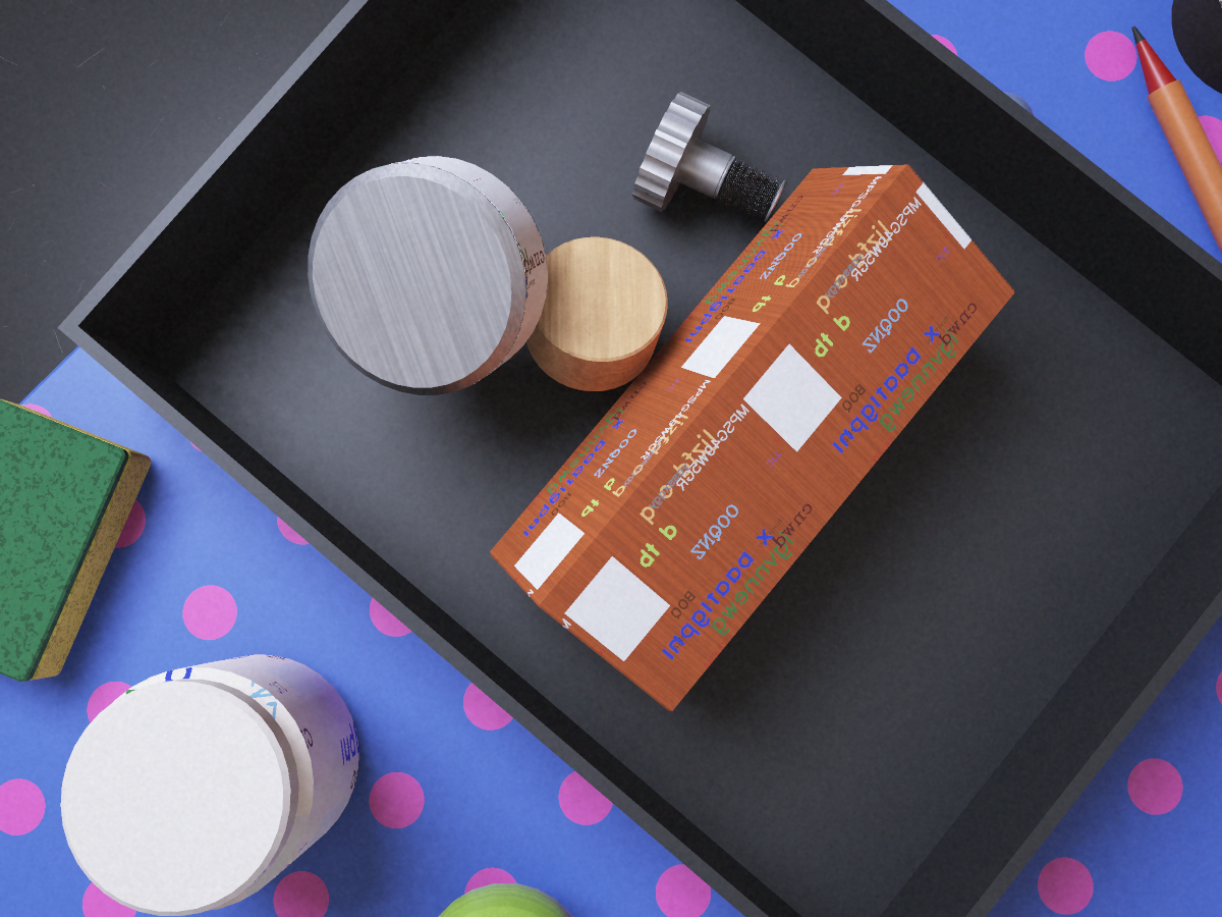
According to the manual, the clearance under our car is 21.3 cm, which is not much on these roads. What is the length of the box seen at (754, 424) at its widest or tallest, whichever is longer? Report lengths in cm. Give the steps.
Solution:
Depth ≈ 44.5 cm
Endpoints: (576, 636), (936, 197)
Size in the image = √((936 - 576)² + (636 - 197)²) = 568 px
Focal length ≈ 1230 px
Actual size = depth × size in the image / focal length = 44.5 × 568 / 1230 = 20.5 cm
